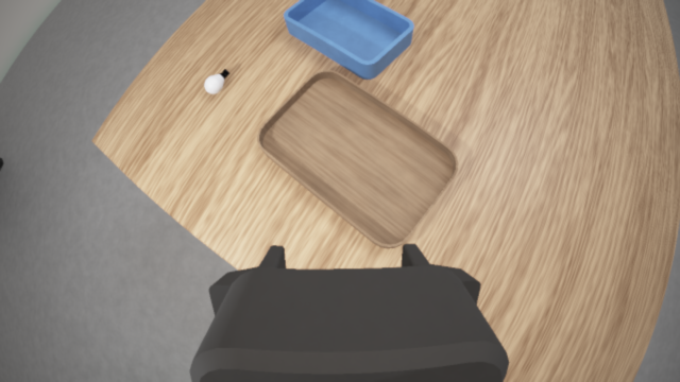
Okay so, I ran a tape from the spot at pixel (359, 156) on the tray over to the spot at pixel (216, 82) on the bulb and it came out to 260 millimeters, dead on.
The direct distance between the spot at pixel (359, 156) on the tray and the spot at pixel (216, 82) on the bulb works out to 260 millimeters.
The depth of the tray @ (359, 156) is 429 millimeters.
